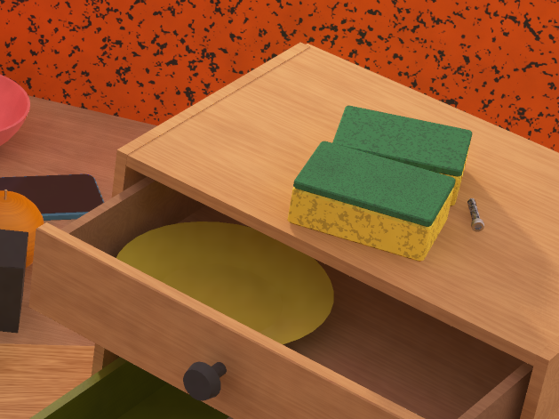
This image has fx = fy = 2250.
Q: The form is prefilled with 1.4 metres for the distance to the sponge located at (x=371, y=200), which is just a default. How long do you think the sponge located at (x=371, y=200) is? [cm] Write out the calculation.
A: Depth ~ 161.7 cm
Edges: (295, 179), (444, 221)
Size in the image = sqrt((444 - 295)**2 + (221 - 179)**2) = 155 px
Actual size = depth * size in the image / focal length = 161.7 * 155 / 2250 = 11.1 cm
